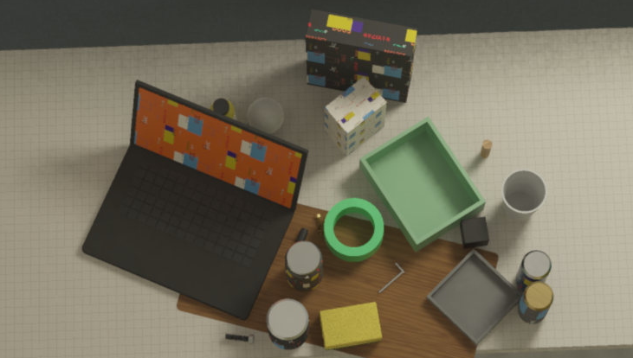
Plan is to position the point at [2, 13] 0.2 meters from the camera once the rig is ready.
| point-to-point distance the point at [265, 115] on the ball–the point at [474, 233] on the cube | 0.44 meters. |
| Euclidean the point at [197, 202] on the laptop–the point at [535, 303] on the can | 0.65 meters. |
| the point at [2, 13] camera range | 3.99 meters. |
